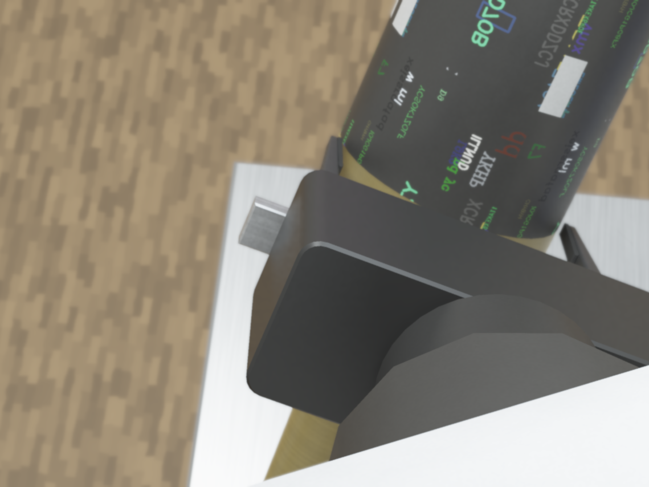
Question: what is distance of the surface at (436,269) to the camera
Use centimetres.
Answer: The depth is 41.3 cm.

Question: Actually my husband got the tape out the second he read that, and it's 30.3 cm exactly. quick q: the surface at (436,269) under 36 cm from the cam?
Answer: yes

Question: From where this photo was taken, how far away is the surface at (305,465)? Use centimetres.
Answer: Depth: 42.1 cm.

